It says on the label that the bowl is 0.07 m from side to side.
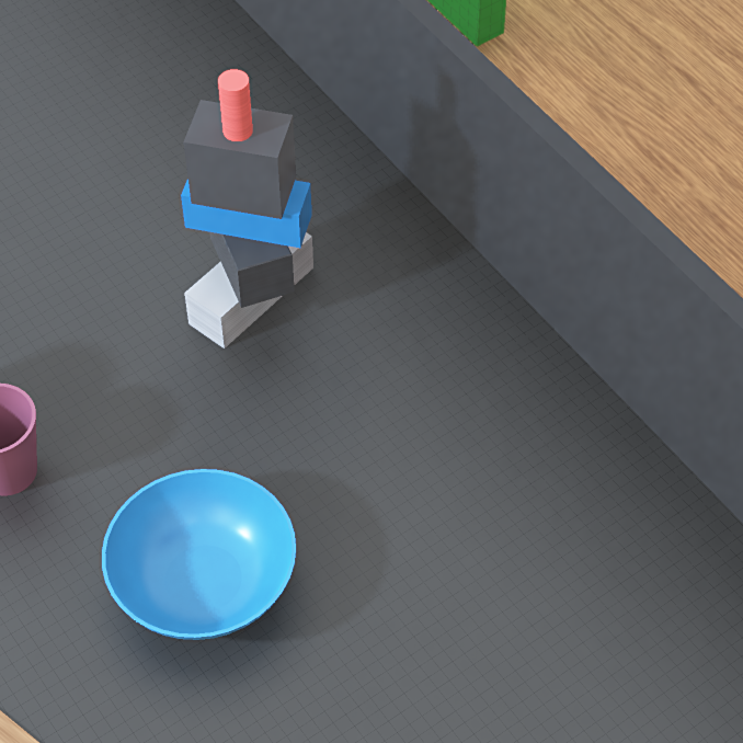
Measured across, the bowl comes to 0.07 m.
